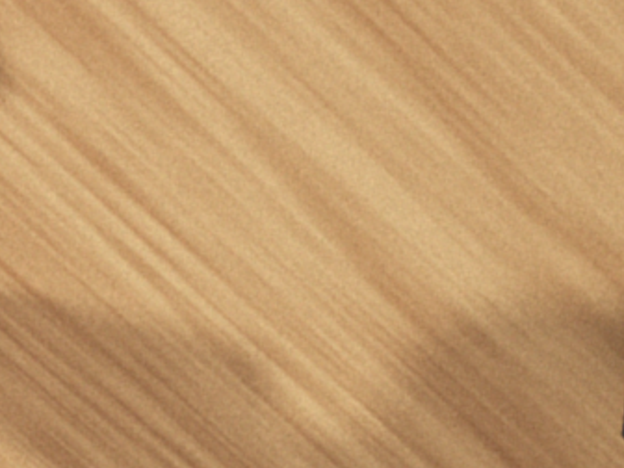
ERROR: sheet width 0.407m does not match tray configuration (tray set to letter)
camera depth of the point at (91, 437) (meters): 0.133
